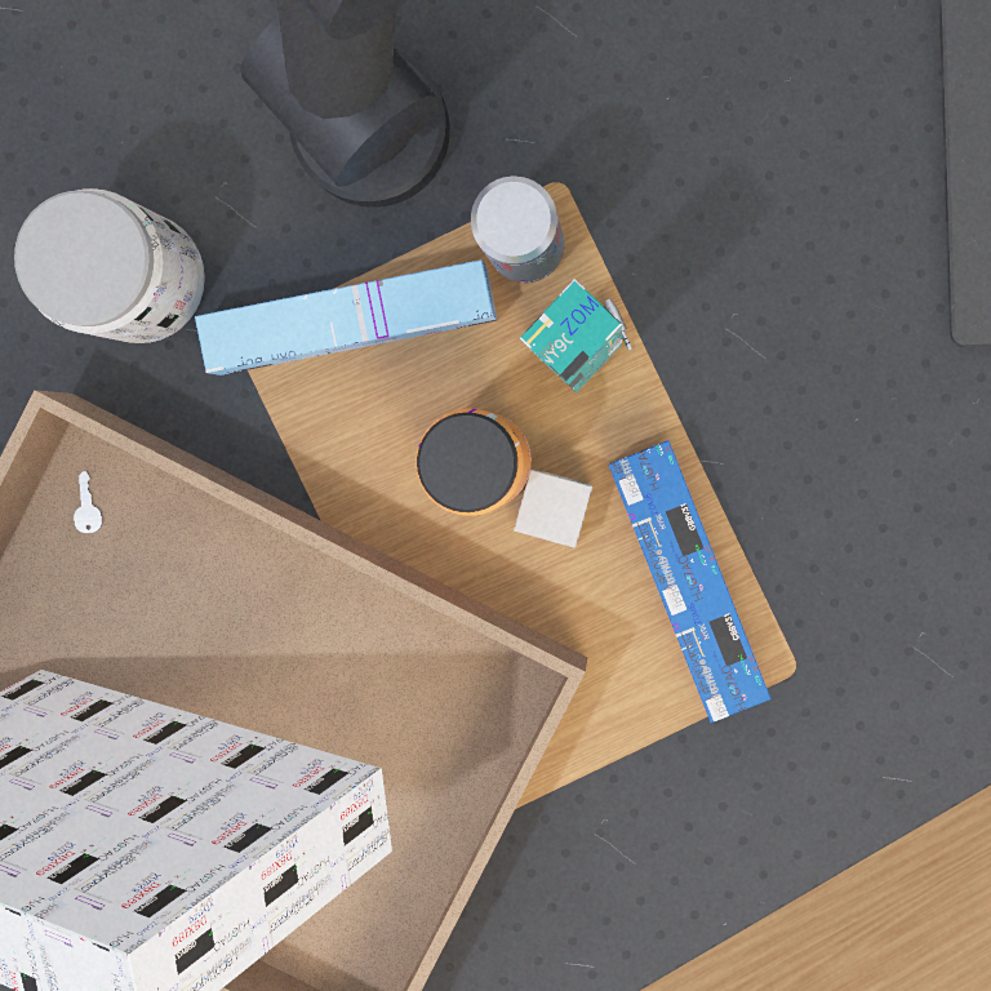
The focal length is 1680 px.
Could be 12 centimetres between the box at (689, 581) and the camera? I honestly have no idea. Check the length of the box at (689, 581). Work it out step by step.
Distance ≈ 112.2 cm
Edge pixels: (638, 451), (740, 709)
Size in pixels = sqrt((740 - 638)^2 + (709 - 451)^2) = 277 px
Real size = distance * size in pixels / focal length = 112.2 * 277 / 1680 = 18.5 cm
